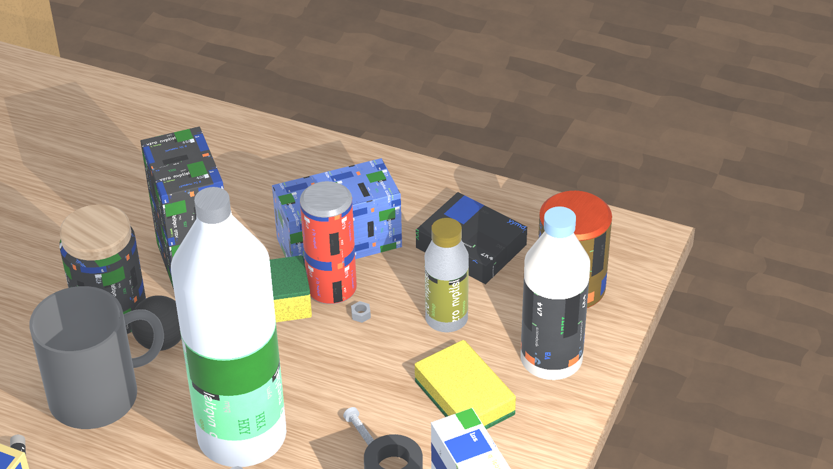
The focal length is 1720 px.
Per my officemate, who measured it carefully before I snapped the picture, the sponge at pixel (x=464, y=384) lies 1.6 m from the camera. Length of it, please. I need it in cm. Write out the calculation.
Distance from the camera: about 160.0 cm (from the question)
Endpoints: (433, 354), (496, 423)
Span in pixels = sqrt((496 - 433)^2 + (423 - 354)^2) = 93 px
True span = distance from the camera * span in pixels / focal length = 160.0 * 93 / 1720 = 8.7 cm
